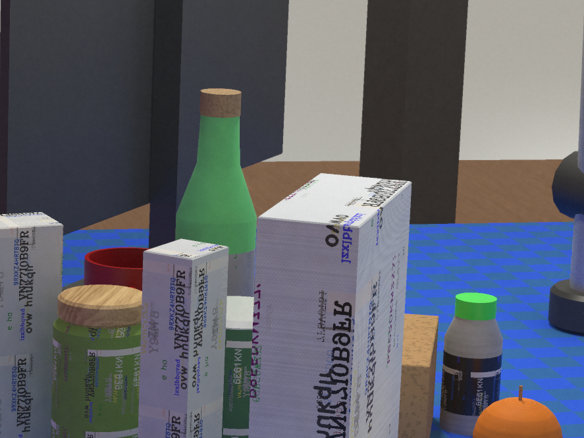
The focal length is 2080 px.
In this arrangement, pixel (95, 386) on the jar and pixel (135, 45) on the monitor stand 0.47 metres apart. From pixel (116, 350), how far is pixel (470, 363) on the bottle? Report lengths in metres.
About 0.3 m.
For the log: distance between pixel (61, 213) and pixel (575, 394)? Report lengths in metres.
About 0.43 m.
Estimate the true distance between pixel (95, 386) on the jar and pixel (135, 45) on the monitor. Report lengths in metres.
0.47 m.
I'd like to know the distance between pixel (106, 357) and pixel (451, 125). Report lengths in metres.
About 2.98 m.
